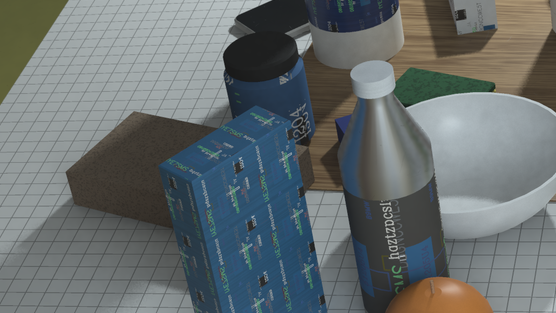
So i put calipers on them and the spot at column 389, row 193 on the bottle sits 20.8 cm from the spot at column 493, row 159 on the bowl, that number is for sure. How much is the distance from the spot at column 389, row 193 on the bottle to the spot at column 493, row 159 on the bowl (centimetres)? 20.8 cm
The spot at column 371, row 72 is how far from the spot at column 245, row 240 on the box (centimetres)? Straight line: 12.4 cm.
